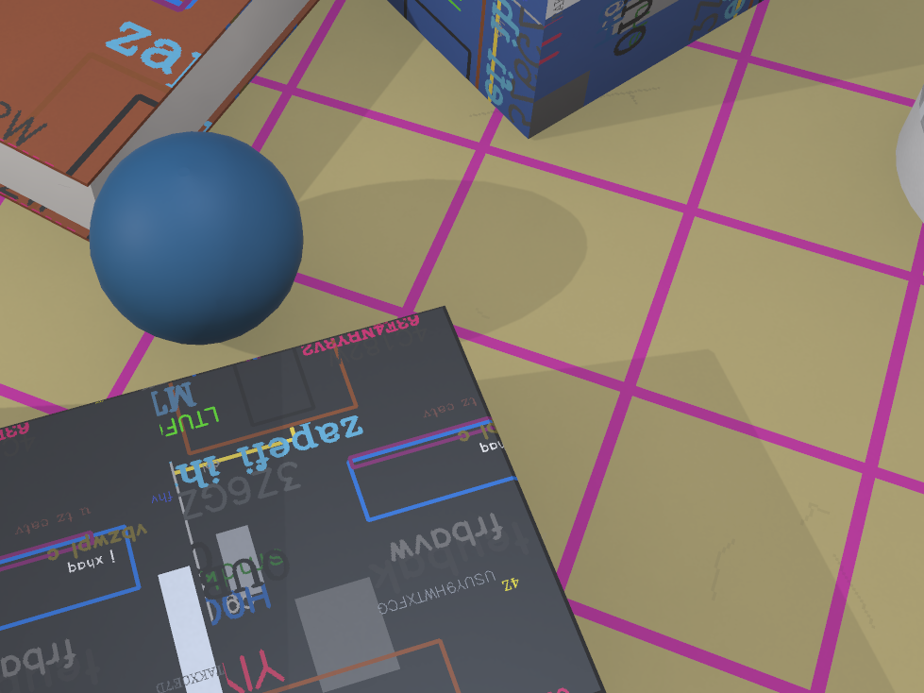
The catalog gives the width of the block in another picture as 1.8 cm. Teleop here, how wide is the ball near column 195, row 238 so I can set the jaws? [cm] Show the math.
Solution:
Distance: about 24.5 cm
Endpoints: (101, 190), (291, 285)
Span in pixels = sqrt((291 - 101)^2 + (285 - 190)^2) = 212 px
Focal length: about 1350 px
Physical span = distance * span in pixels / focal length = 24.5 * 212 / 1350 = 3.8 cm
